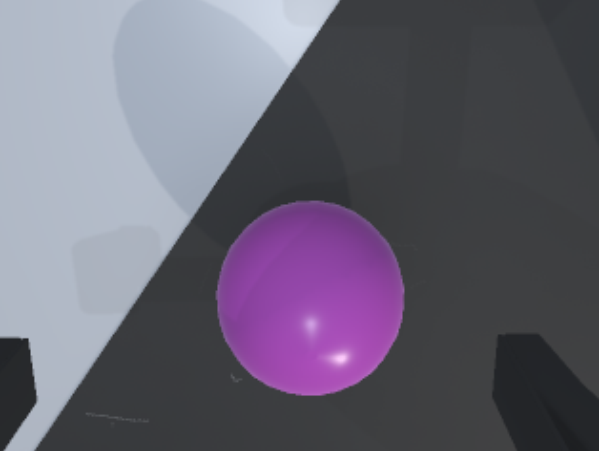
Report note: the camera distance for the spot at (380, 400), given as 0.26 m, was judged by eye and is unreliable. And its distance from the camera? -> 0.231 m.
